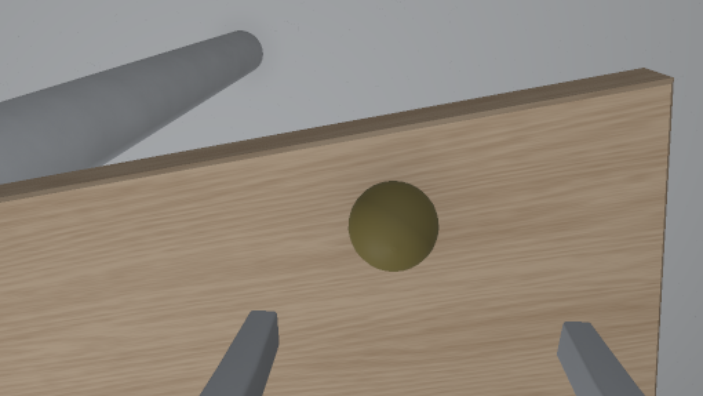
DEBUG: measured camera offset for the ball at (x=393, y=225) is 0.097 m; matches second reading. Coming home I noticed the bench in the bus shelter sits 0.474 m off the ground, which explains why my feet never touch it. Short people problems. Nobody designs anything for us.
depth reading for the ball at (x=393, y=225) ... 0.097 m
